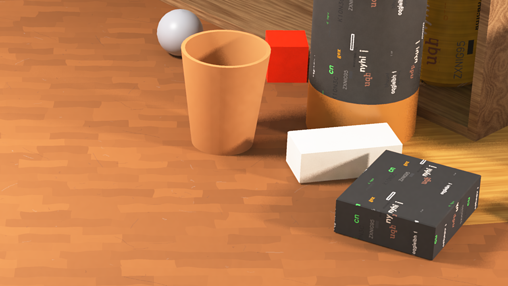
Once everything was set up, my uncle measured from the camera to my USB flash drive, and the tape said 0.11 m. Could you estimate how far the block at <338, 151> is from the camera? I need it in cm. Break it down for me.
Physical size ~ 8.9 cm
Edges: (286, 158), (402, 147)
Size in pixels = sqrt((402 - 286)**2 + (158 - 147)**2) = 117 px
Focal length ~ 1880 px
Distance from the camera = focal length * physical size / size in pixels = 1880 * 8.9 / 117 = 143.0 cm
